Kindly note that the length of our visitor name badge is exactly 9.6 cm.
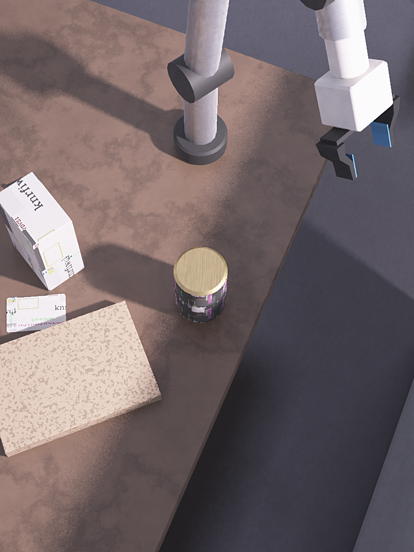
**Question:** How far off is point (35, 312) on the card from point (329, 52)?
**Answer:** 61.6 cm

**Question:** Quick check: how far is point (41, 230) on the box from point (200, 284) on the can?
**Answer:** 22.5 cm

